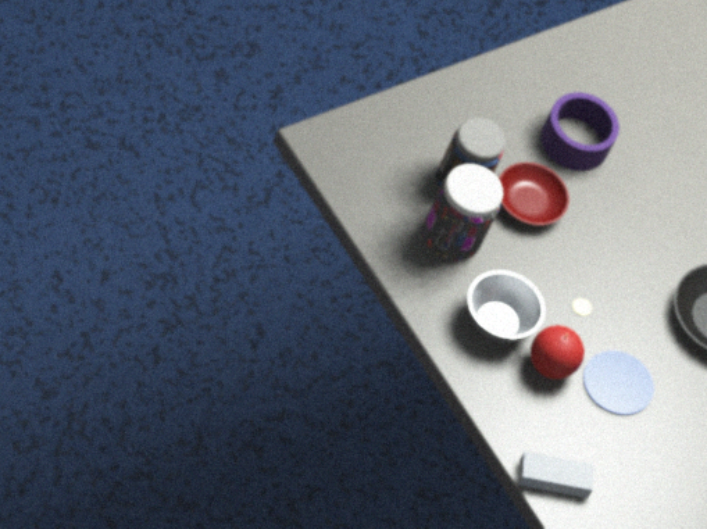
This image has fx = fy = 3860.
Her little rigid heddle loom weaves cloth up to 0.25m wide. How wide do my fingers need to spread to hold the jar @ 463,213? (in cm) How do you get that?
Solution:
Depth ≈ 488.7 cm
Edges: (435, 198), (489, 226)
Apparent size = √((489 - 435)² + (226 - 198)²) = 61 px
True size = depth × apparent size / focal length = 488.7 × 61 / 3860 = 7.7 cm
